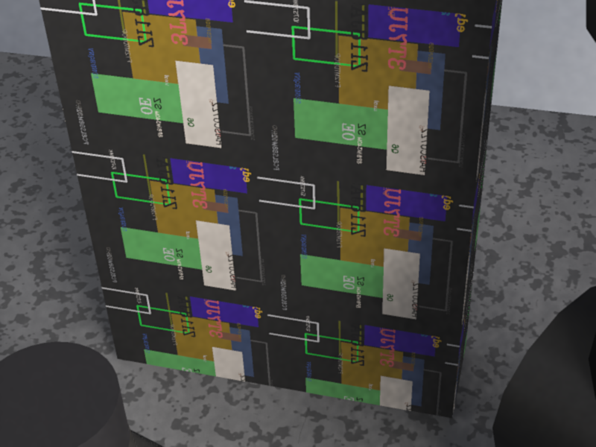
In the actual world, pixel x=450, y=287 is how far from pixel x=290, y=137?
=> Around 11.1 cm.
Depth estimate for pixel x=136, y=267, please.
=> Around 58.1 cm.
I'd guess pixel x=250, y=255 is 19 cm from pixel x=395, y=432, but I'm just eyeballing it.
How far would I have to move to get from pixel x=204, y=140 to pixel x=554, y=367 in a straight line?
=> Around 19.9 cm.
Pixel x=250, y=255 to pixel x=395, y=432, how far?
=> Around 13 cm.
